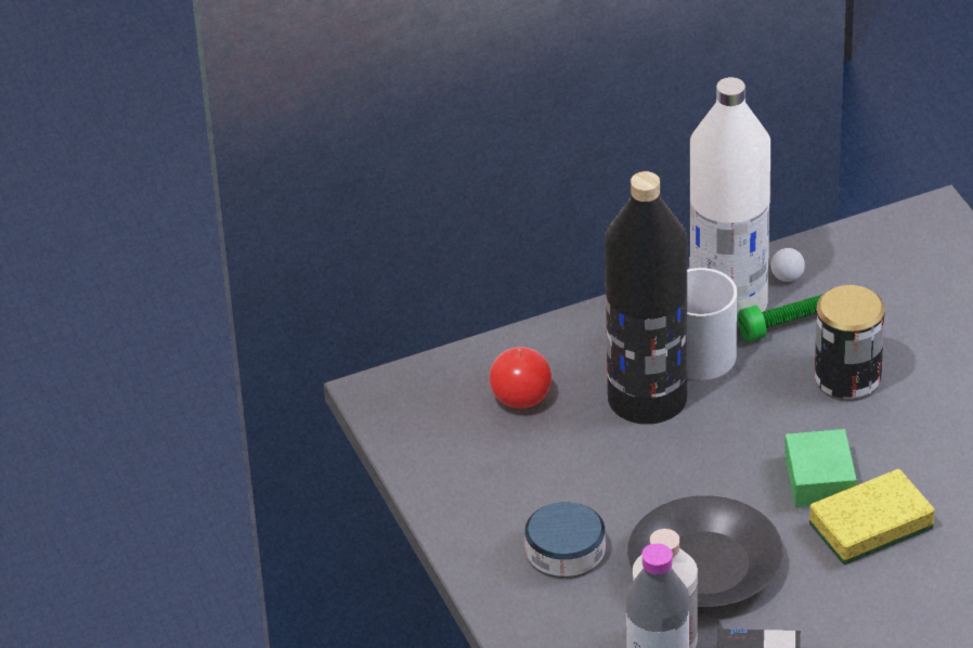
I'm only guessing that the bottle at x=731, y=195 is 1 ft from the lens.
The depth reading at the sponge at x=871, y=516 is 13 ft.
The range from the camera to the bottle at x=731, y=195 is 14 ft.
